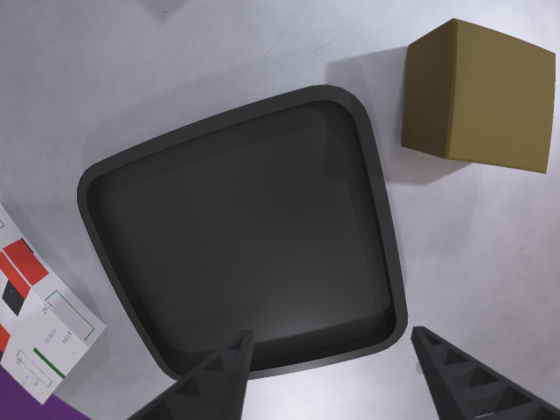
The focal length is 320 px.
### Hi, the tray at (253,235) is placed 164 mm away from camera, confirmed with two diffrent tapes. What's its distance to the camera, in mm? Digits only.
164

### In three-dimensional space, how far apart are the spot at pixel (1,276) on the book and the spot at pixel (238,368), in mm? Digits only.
204

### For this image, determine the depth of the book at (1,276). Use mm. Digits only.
160

